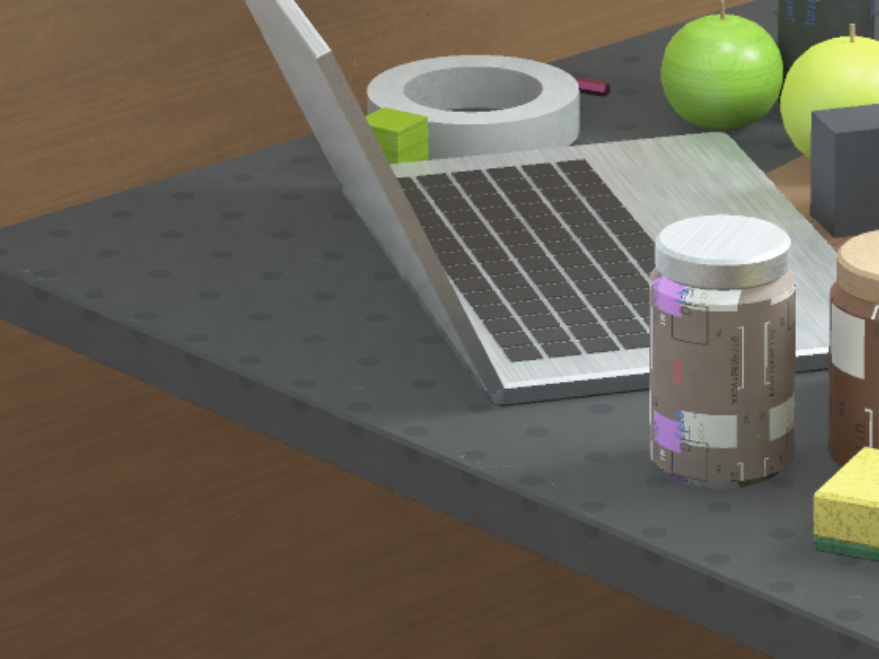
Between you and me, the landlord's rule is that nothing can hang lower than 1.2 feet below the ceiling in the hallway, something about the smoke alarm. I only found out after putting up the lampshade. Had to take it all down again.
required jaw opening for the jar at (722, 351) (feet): 0.2
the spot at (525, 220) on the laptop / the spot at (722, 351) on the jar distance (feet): 1.1
